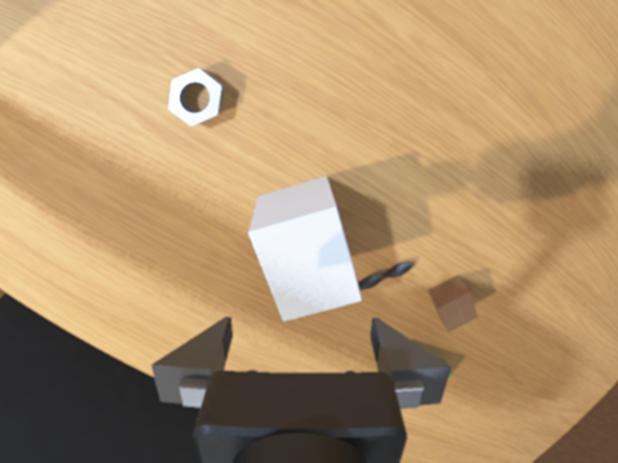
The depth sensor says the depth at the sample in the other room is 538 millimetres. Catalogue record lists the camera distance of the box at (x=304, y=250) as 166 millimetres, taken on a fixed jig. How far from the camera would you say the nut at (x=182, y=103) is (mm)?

about 180 millimetres

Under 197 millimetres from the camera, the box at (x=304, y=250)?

yep

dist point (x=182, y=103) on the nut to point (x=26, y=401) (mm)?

about 426 millimetres

